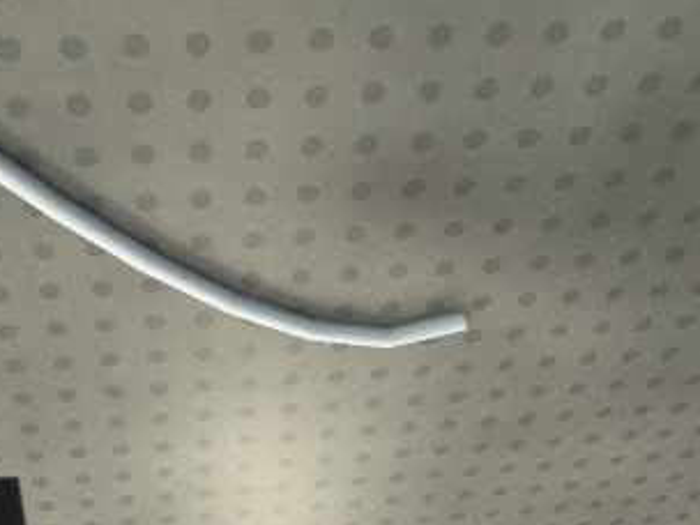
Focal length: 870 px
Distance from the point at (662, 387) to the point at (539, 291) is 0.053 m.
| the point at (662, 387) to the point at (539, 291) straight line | 0.053 m |
